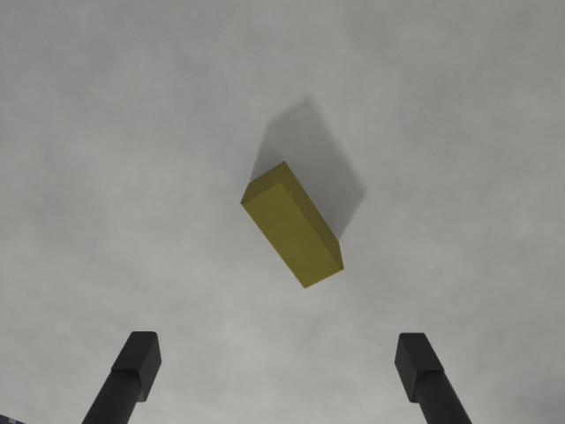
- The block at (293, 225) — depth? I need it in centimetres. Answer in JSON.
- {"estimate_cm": 19.5}
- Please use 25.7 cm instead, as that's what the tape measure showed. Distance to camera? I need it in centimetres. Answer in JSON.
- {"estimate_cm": 25.7}
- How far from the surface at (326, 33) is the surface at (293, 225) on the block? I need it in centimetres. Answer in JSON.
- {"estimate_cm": 14}
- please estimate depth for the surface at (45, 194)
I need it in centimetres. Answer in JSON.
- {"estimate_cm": 31.1}
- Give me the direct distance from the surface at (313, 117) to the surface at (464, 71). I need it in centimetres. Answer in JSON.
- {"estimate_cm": 11.3}
